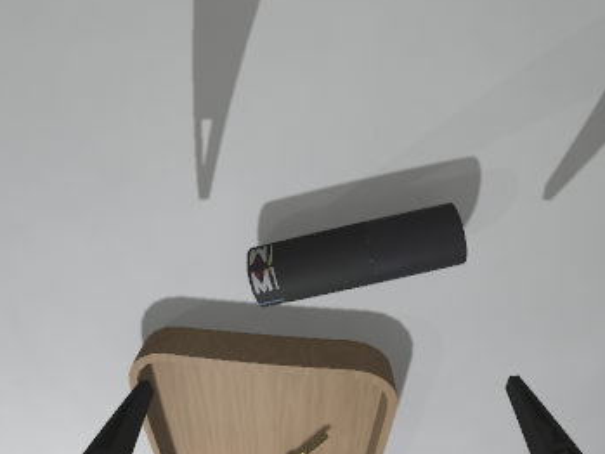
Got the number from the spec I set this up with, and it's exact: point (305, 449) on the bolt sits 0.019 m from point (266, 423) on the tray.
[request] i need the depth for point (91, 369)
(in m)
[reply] 0.134 metres
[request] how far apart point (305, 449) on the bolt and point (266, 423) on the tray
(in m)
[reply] 0.019 metres
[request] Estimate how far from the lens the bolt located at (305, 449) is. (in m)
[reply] 0.136 metres
